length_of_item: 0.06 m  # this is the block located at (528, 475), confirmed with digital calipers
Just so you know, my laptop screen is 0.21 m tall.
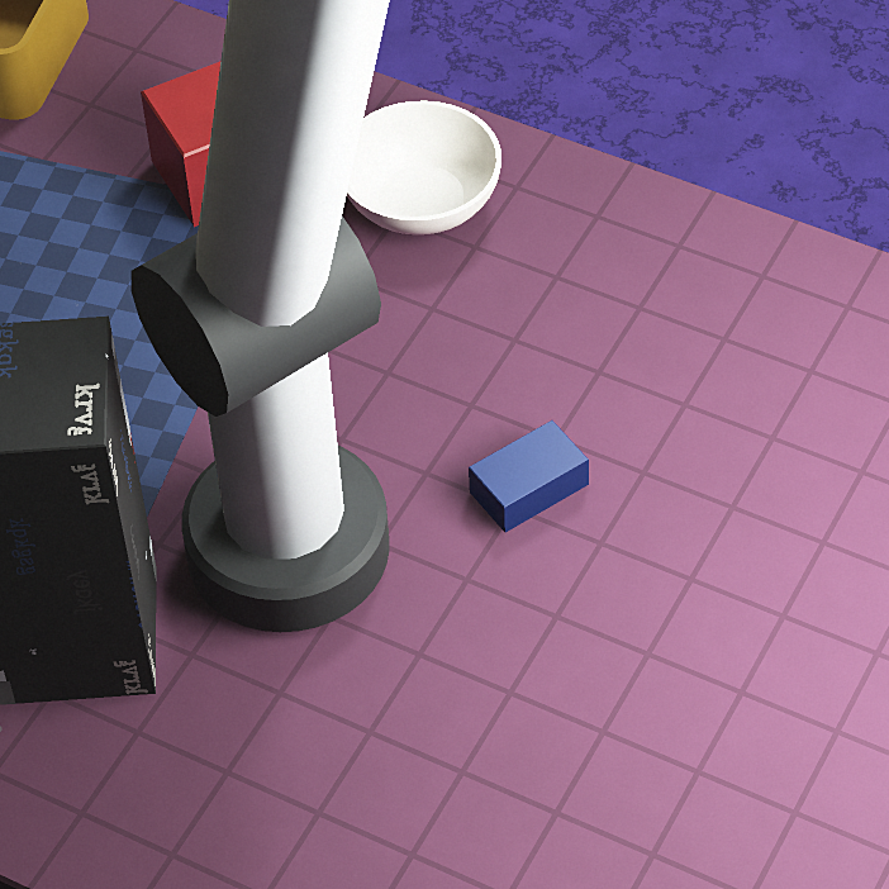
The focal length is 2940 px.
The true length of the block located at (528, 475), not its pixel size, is 0.06 m.
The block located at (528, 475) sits 1.56 m from the camera.
